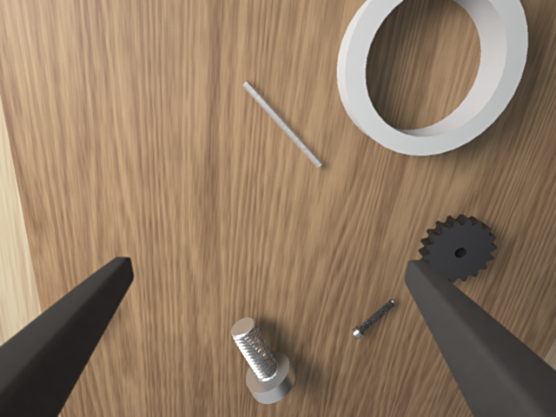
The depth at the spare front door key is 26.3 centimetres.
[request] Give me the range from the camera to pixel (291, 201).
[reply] 23.9 centimetres
